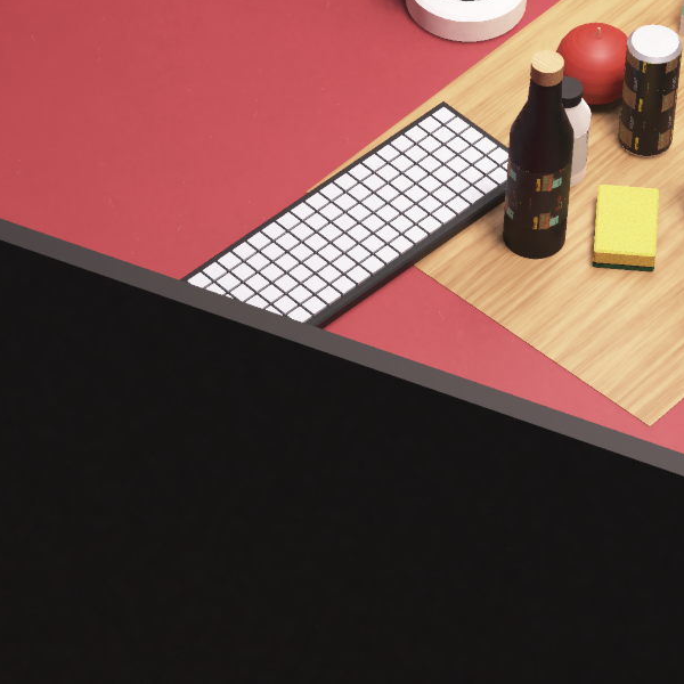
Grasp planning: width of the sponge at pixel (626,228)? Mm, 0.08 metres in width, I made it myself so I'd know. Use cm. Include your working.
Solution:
Actual size = 8.0 cm, as given
There's nothing to calculate: the width is 8.0 cm.
